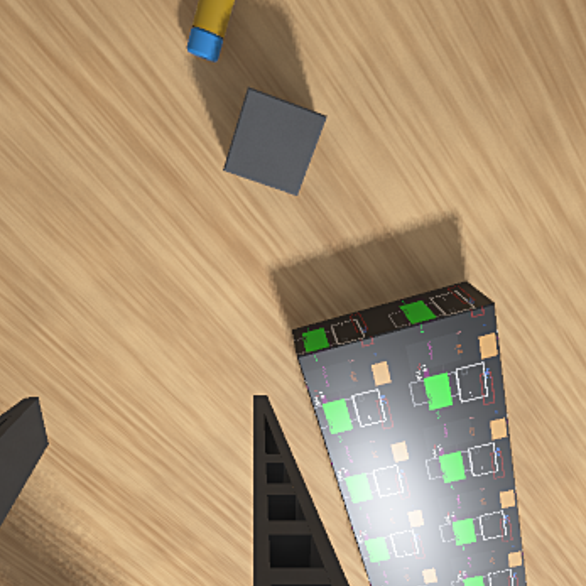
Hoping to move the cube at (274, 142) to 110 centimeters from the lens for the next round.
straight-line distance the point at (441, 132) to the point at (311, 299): 9.9 centimeters
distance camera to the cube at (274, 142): 17 centimeters
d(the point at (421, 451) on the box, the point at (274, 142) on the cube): 17.5 centimeters
